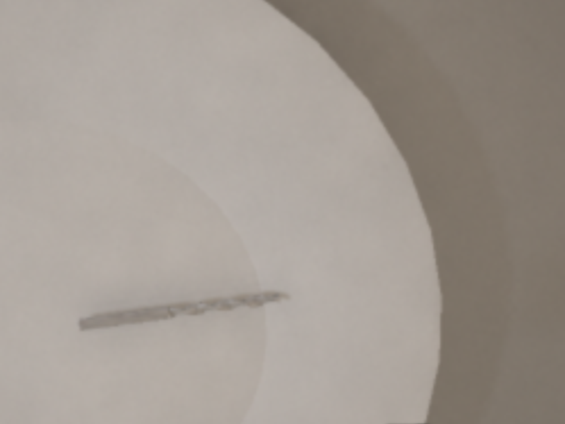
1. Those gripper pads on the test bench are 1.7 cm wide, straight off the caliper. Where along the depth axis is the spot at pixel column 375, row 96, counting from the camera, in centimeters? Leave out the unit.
20
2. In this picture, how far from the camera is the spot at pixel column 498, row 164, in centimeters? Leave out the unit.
21
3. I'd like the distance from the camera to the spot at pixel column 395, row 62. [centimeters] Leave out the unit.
19.8
